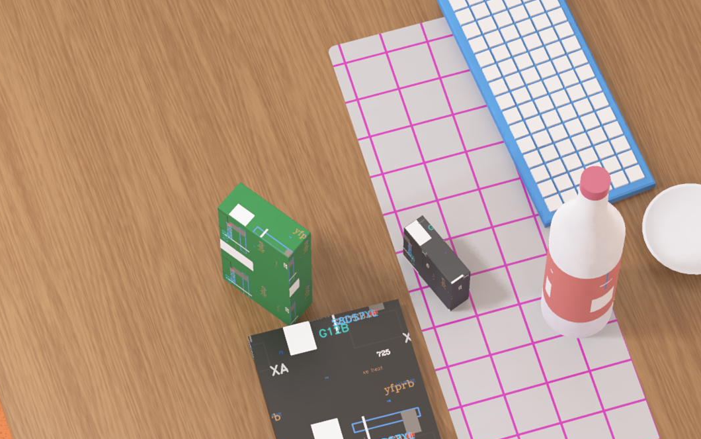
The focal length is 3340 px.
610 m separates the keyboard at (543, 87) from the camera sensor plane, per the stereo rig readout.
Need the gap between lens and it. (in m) Roughly 3.65 m. The 610 m figure must have the wrong number or unit.
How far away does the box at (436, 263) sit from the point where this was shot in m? 3.5 m
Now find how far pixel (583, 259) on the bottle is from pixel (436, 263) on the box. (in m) 0.2 m
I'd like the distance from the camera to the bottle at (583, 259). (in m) 3.37 m
